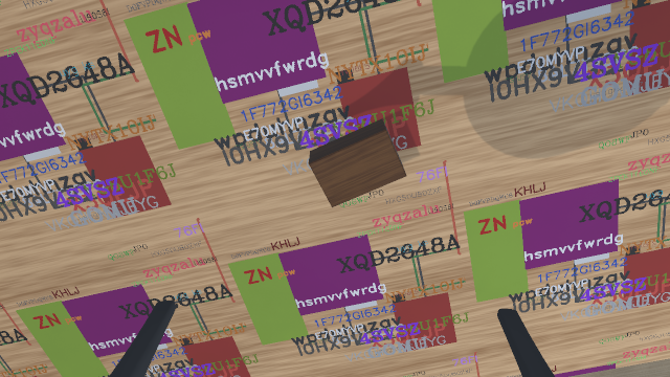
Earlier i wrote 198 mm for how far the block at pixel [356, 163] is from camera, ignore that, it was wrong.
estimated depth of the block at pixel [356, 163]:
238 mm.
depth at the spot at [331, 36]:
230 mm.
